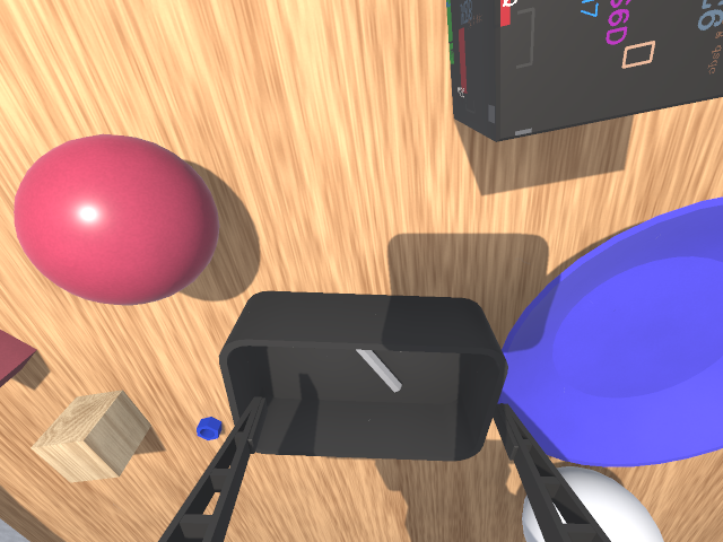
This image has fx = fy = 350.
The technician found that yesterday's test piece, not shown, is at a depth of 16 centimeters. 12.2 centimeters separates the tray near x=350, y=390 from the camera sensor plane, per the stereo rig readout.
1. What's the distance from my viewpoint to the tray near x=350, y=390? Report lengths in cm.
12.2 centimetres
